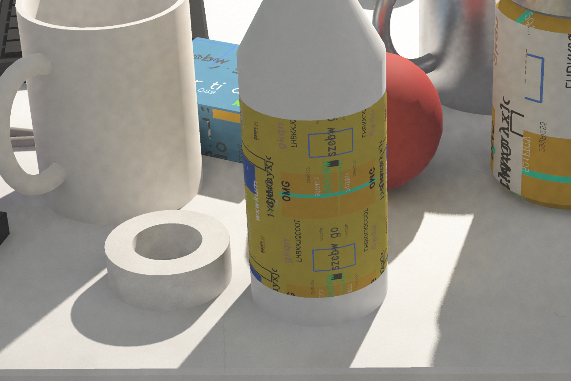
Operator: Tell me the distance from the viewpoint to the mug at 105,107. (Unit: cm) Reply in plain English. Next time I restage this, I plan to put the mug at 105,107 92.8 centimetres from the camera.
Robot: It's roughly 68.6 centimetres from the lens.
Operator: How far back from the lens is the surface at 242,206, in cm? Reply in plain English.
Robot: Estimated at 72.8 centimetres.
